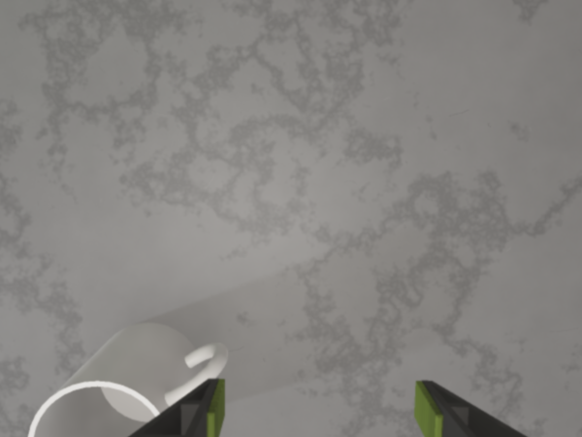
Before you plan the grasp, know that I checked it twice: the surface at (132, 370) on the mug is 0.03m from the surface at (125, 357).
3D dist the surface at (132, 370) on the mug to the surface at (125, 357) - 0.03m
